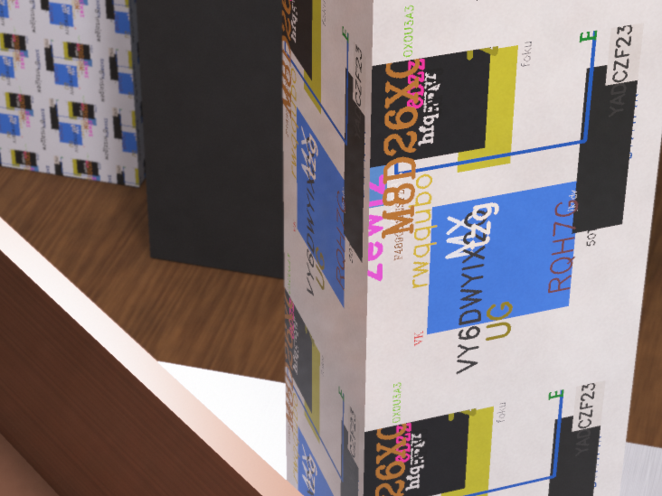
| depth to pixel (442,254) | 445 mm |
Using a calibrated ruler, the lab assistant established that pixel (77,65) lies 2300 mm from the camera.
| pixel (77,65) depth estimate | 2300 mm |
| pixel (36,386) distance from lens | 530 mm |
